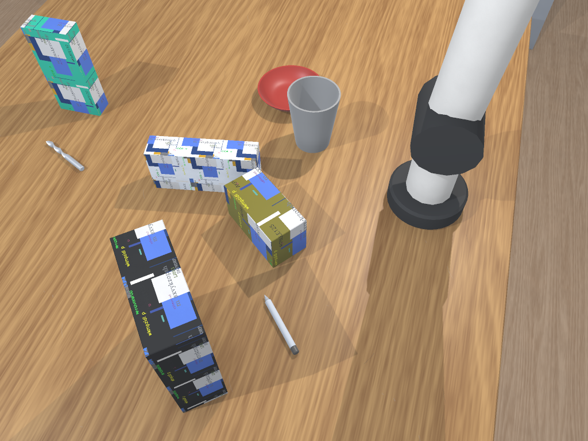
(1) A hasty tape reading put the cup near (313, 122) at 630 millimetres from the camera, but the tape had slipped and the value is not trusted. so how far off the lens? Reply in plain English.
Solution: I'd estimate 851 millimetres.
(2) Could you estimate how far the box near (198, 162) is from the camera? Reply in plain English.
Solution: It's roughly 818 millimetres from the lens.
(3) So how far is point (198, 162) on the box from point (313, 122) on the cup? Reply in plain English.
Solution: 194 millimetres
